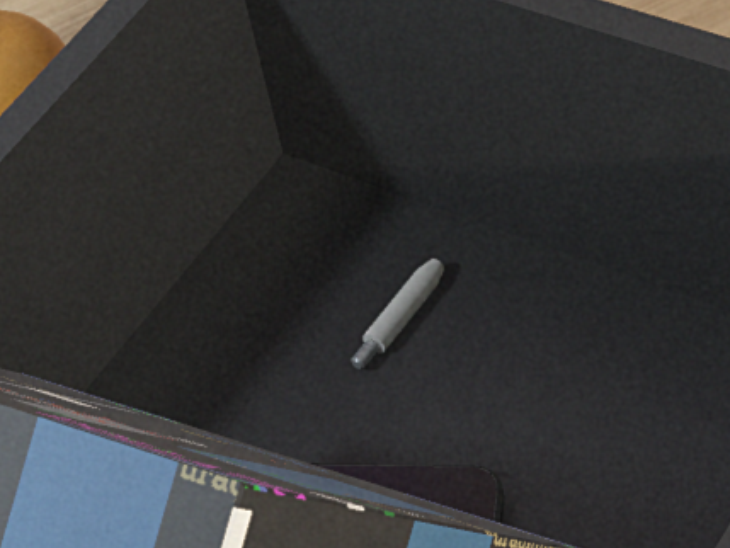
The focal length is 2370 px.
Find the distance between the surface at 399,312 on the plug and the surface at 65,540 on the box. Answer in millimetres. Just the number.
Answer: 350
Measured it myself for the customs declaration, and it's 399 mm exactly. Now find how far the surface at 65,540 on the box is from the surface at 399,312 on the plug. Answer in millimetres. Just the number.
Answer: 399
